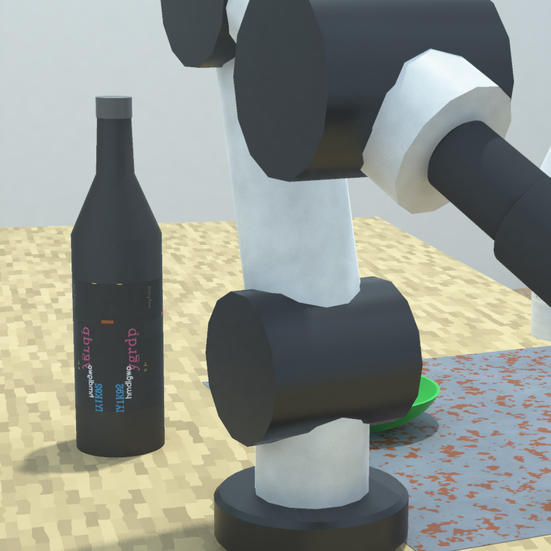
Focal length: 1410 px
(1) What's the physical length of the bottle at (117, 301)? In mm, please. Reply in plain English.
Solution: The span of the bottle at (117, 301) along its longest direction is 303 mm.
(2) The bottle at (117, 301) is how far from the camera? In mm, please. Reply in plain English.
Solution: The range from the camera to the bottle at (117, 301) is 1164 mm.
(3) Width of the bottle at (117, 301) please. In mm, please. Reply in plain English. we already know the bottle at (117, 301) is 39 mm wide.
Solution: The width across the bottle at (117, 301) works out to 39 mm.
